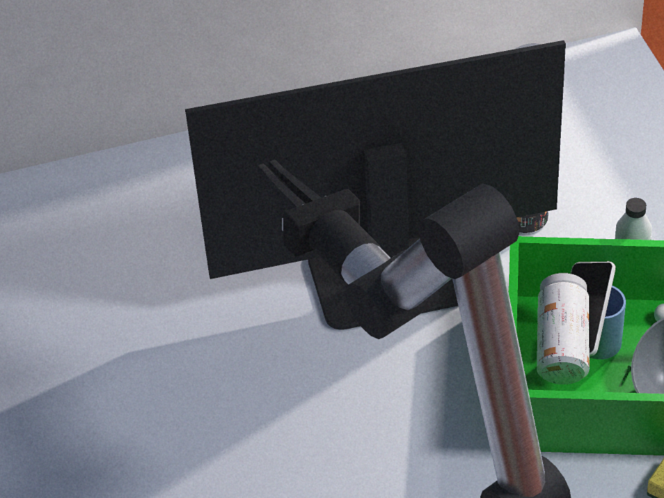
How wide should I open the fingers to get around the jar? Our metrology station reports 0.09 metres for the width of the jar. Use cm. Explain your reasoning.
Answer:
Physical size ≈ 9.0 cm (your figure)
So the width is 9.0 cm.
